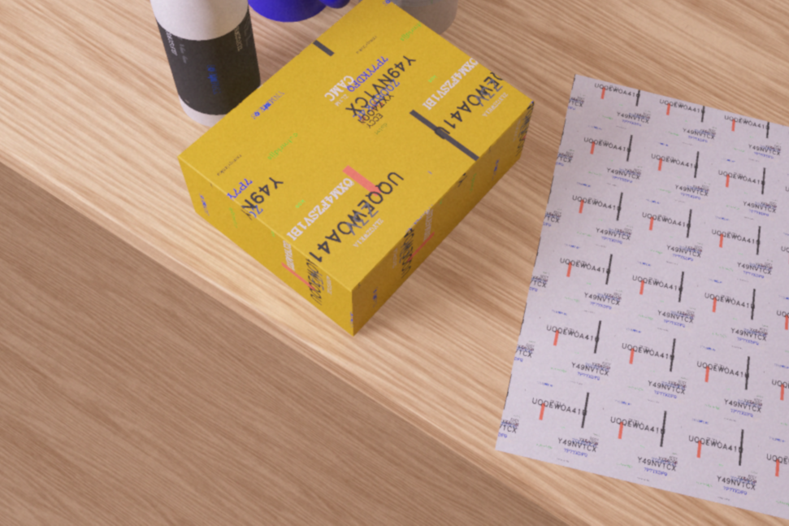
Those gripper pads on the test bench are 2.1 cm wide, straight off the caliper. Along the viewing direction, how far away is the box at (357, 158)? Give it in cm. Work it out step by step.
True span ≈ 19.0 cm
Edges: (254, 258), (453, 45)
Span in the image = sqrt((453 - 254)^2 + (258 - 45)^2) = 291 px
Focal length ≈ 950 px
Distance from the camera = focal length * true span / span in the image = 950 * 19.0 / 291 = 62.0 cm
